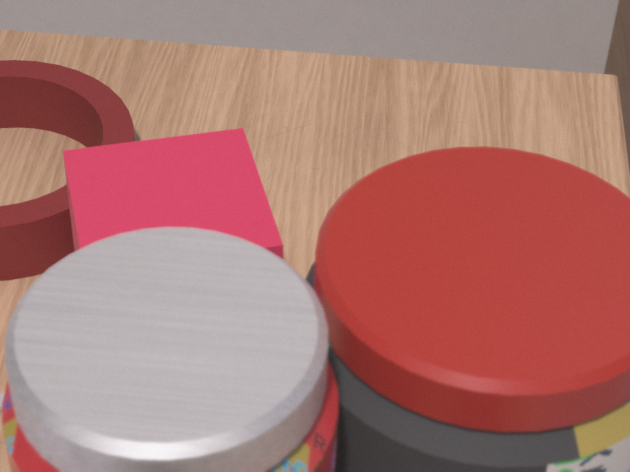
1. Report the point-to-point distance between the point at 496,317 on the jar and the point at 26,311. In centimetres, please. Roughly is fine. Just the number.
10
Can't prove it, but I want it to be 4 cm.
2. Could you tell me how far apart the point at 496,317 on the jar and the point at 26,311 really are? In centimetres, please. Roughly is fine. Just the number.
10
